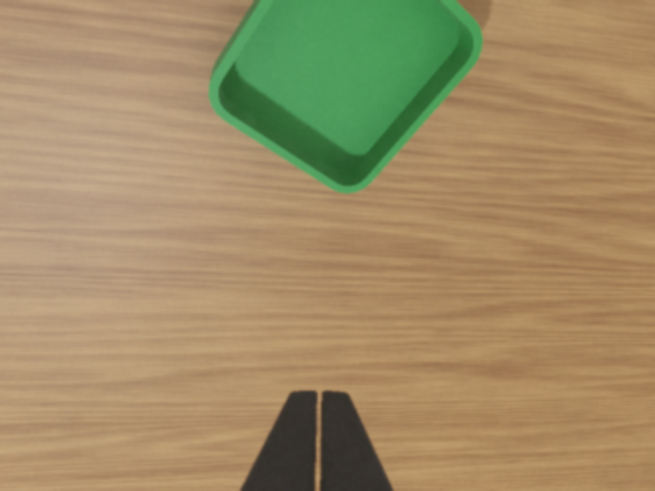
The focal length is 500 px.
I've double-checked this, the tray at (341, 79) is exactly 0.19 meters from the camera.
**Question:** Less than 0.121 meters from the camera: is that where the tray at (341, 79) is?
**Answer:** No.

